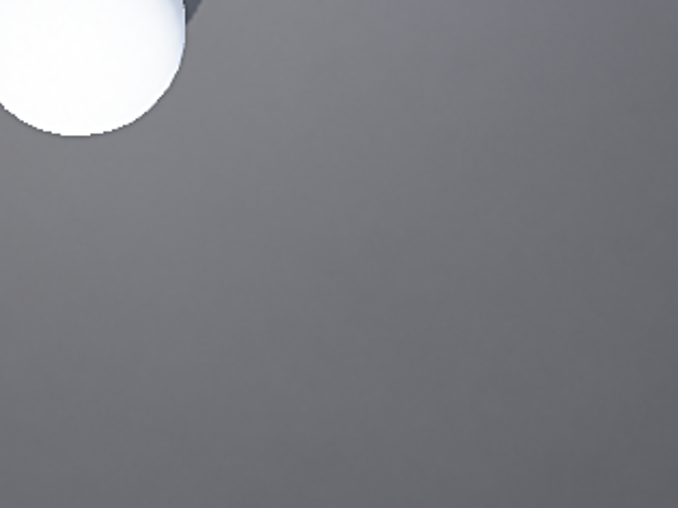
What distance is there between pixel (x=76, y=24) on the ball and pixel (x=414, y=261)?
approximately 0.106 m
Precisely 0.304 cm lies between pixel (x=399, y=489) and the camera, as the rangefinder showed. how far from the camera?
It looks closer to 0.304 m, so I'd double-check that 0.304 cm.
